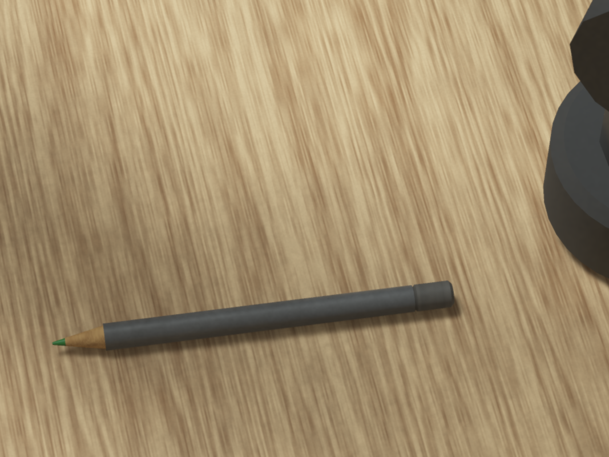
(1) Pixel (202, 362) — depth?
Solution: 31.7 inches
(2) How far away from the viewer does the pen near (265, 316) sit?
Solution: 31.7 inches
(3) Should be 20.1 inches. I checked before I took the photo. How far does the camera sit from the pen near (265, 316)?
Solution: 20.1 inches
